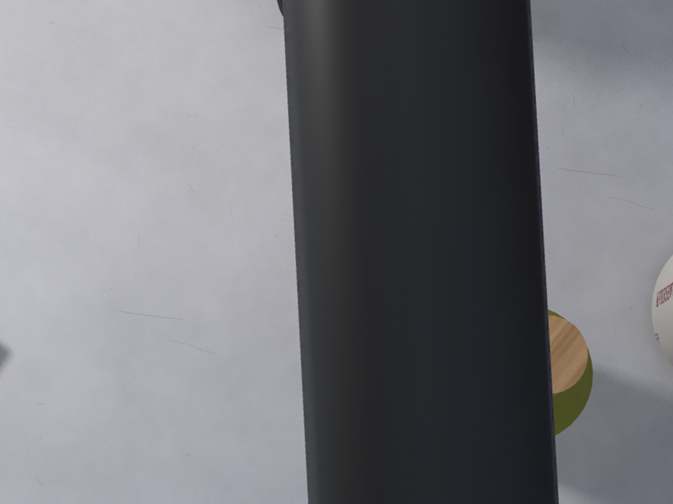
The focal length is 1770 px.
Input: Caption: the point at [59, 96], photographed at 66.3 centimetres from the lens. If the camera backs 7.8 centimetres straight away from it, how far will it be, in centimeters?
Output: 74.1
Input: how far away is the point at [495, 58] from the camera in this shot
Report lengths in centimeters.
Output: 21
